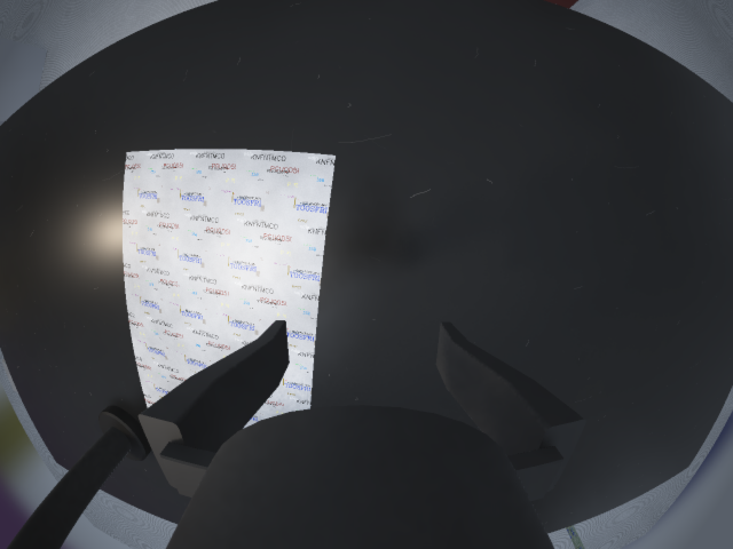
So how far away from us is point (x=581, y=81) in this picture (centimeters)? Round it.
19cm

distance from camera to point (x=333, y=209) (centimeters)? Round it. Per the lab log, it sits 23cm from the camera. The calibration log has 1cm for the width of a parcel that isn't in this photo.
23cm

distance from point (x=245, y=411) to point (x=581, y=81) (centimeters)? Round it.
34cm

